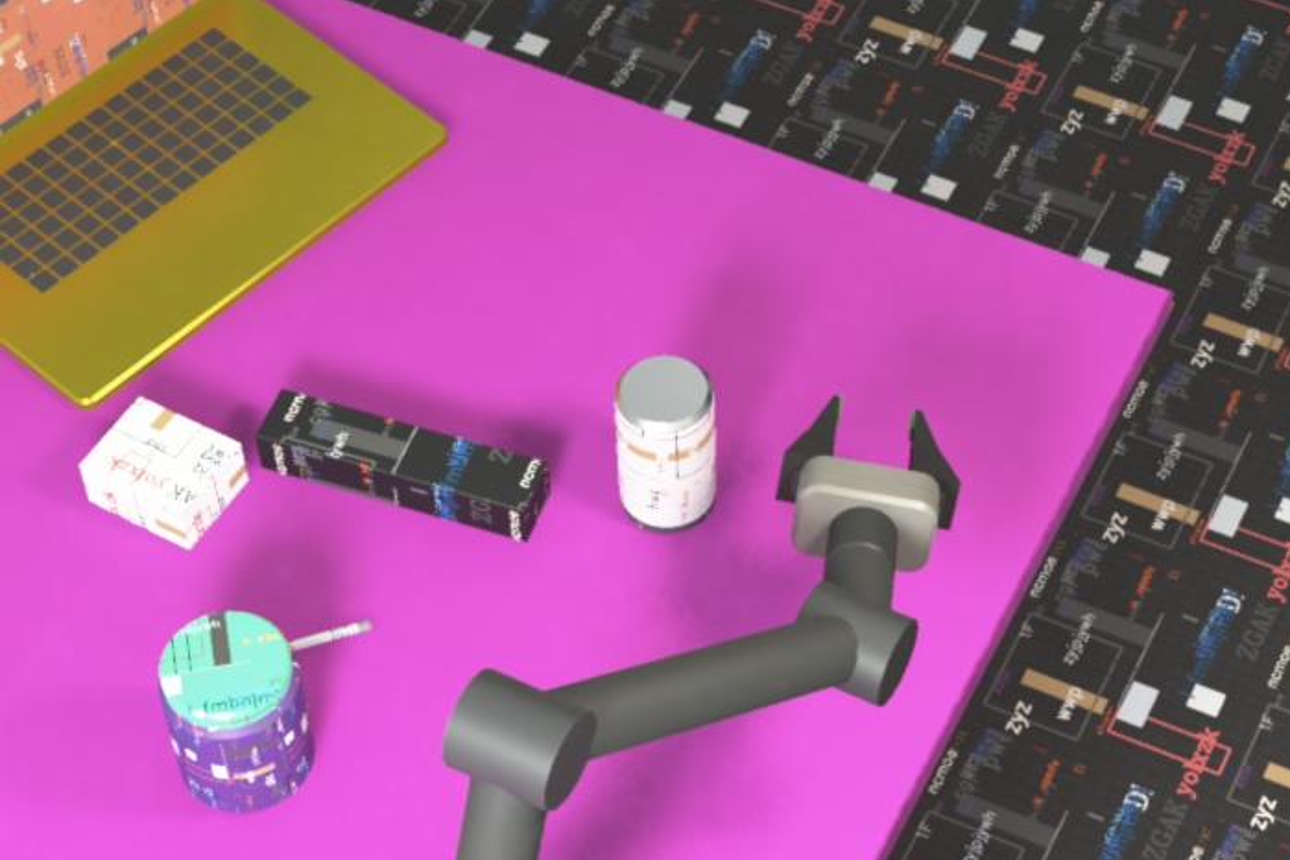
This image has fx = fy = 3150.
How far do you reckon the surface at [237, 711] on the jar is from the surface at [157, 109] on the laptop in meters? 0.63 metres
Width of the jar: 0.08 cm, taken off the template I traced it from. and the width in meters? 0.08 cm can't be right. It looks like about 0.08 metres.
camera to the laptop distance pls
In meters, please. 2.38 metres
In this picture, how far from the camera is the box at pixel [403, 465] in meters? 2.15 metres
